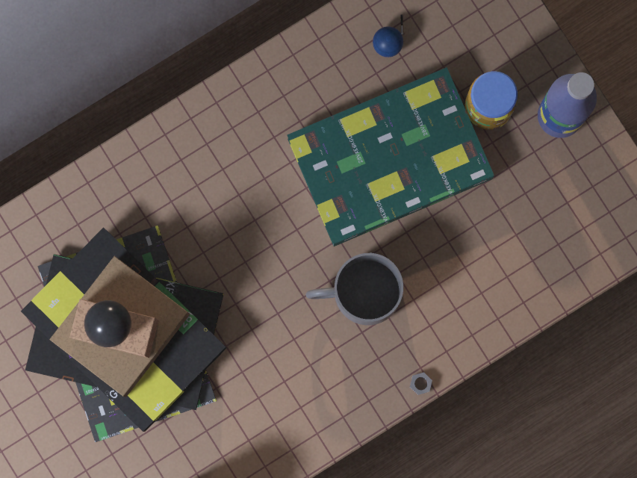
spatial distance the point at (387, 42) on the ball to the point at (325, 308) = 0.35 m
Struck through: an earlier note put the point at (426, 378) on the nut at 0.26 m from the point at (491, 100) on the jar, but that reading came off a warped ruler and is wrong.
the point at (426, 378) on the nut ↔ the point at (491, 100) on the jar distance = 0.36 m
